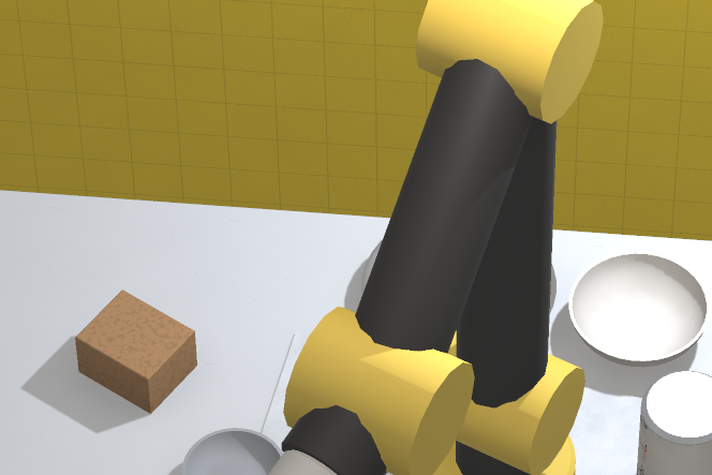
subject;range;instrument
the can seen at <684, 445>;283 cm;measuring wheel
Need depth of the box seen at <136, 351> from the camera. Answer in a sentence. That's 296 cm.
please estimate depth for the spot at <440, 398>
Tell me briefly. 250 cm from the camera.
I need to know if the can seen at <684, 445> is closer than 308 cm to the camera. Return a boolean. True
